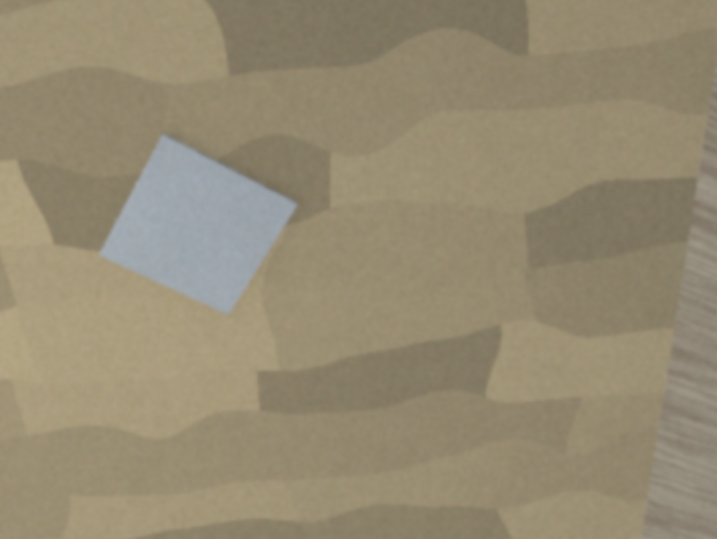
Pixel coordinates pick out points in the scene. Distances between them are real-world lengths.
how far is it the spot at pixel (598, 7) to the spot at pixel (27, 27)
~0.2 metres.
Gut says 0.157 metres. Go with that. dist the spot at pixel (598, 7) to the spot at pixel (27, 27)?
~0.2 metres.
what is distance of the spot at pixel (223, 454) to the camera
~0.401 metres.
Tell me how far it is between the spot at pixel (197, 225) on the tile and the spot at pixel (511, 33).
~0.137 metres.
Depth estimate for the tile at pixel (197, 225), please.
~0.341 metres.
